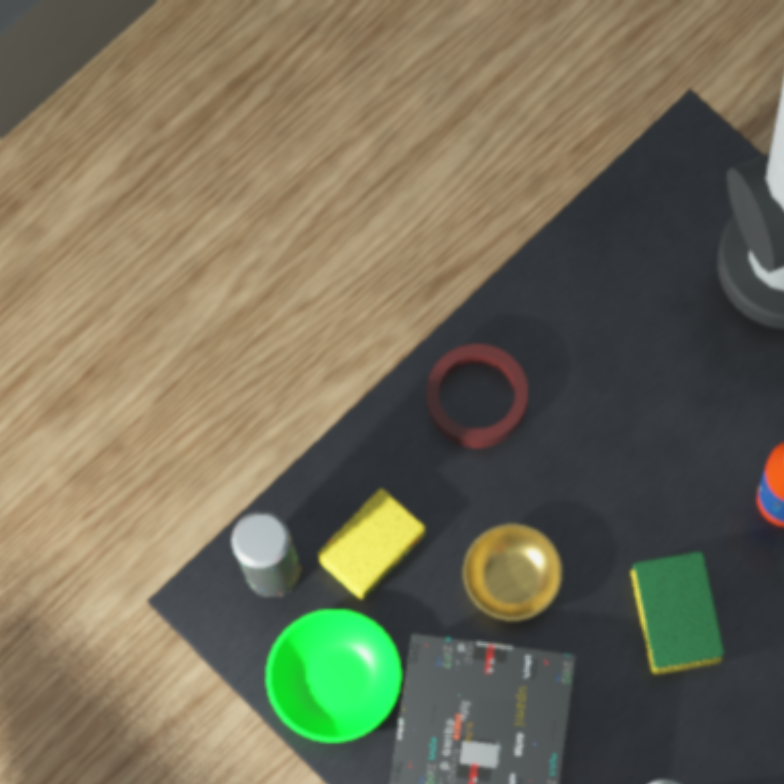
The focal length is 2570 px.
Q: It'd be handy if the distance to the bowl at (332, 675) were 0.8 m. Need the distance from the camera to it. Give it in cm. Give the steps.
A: True size: about 12.5 cm
Endpoints: (267, 676), (398, 676)
Size in the image = 398 - 267 = 131 px
Depth = focal length * true size / size in the image = 2570 * 12.5 / 131 = 245.2 cm
